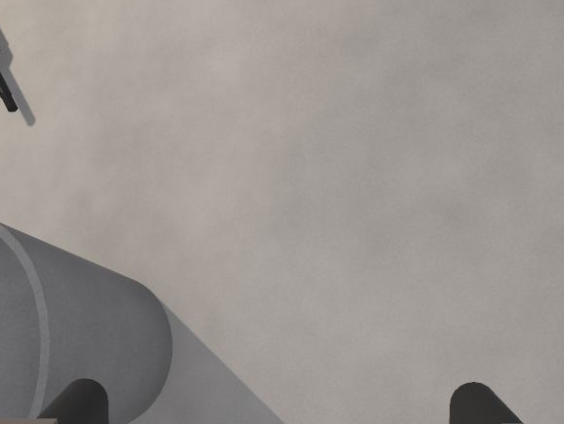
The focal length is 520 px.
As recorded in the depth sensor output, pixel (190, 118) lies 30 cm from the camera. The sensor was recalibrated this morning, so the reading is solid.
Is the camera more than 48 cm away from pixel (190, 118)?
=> no
